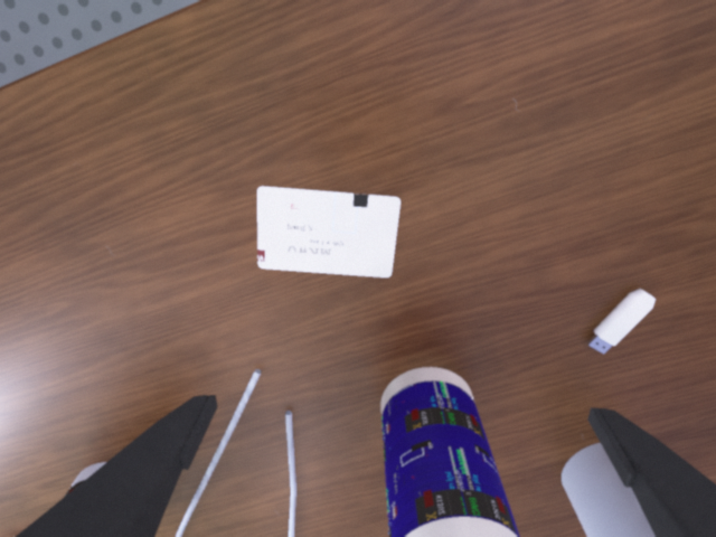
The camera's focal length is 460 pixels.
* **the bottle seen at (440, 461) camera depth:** 25 cm.
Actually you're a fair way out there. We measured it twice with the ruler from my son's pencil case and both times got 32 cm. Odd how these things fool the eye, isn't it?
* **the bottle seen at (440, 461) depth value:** 32 cm.
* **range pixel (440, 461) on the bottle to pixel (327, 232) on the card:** 19 cm.
